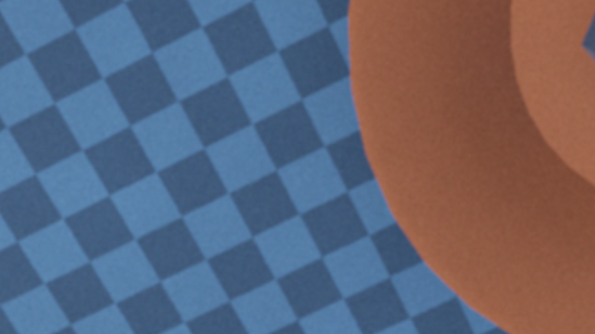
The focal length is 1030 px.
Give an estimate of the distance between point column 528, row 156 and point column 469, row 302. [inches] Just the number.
1.4
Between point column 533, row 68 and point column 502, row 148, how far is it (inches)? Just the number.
0.7
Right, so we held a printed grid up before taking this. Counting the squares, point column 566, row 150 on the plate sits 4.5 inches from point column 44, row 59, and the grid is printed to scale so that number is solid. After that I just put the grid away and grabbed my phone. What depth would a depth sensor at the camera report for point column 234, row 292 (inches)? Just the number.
9.4
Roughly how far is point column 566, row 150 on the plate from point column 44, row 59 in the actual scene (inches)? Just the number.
4.5
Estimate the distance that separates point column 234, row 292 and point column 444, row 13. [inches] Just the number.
3.1
